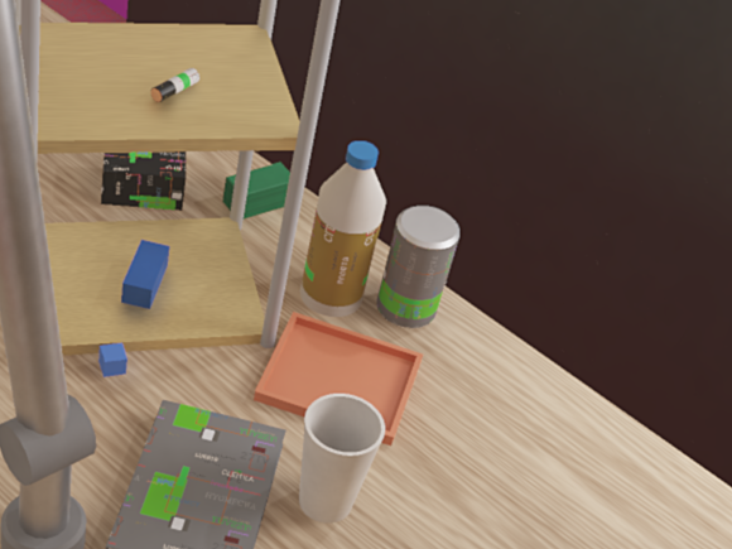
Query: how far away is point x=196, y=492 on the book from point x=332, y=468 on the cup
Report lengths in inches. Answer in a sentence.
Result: Measured point to point, point x=332, y=468 on the cup and point x=196, y=492 on the book are 5.1 inches apart.
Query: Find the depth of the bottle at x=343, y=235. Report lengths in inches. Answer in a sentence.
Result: Along the camera's viewing axis, the bottle at x=343, y=235 is 53.4 inches out.
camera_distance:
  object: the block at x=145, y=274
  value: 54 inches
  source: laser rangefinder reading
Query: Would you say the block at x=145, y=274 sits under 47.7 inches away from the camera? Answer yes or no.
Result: No.
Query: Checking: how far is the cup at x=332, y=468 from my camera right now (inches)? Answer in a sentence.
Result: The z-distance from the camera to the cup at x=332, y=468 is 46 inches.
